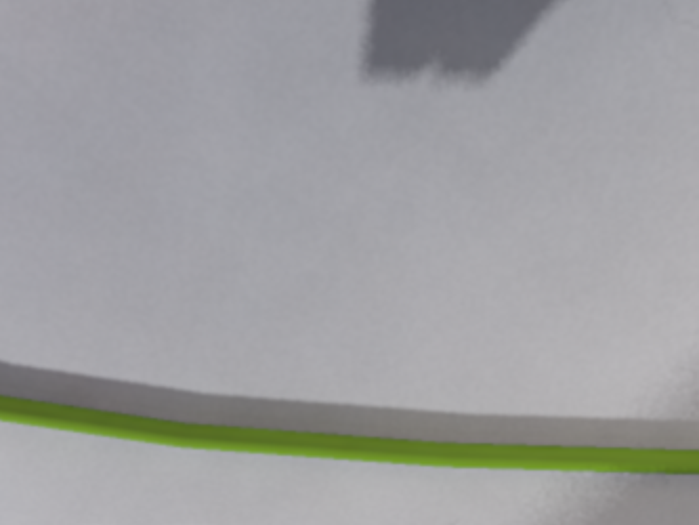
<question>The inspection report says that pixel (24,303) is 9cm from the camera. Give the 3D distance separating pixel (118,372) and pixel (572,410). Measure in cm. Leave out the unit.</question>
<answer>5</answer>
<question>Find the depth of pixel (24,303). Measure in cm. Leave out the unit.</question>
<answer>9</answer>
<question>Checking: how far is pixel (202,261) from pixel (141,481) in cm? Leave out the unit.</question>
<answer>3</answer>
